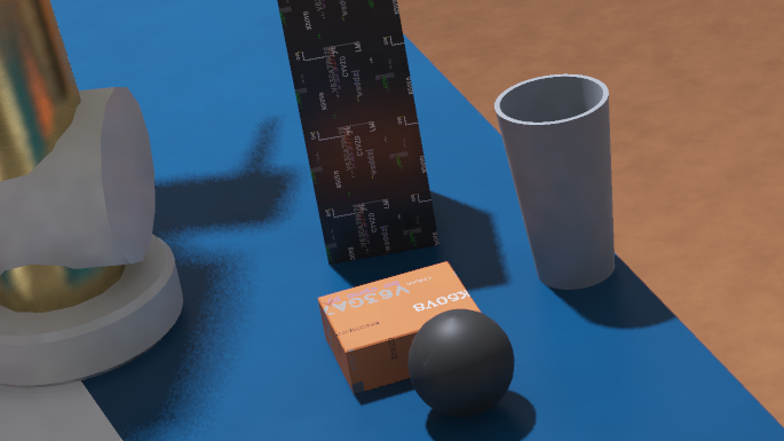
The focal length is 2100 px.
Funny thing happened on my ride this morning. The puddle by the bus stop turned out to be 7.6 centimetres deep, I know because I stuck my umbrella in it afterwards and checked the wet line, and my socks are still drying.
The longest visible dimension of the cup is 12.4 centimetres.
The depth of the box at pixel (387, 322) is 116.7 centimetres.
